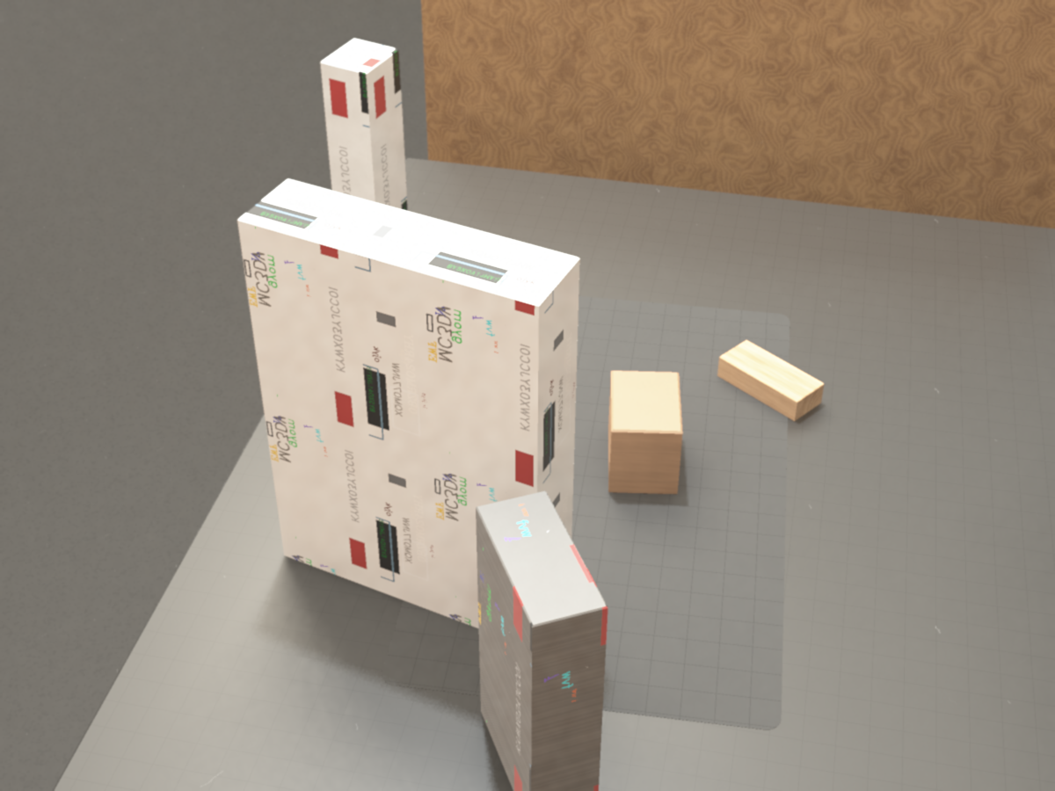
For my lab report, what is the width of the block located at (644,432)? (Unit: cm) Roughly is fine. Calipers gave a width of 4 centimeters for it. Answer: 4 centimeters
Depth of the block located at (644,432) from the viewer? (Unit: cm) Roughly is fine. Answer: 82 centimeters
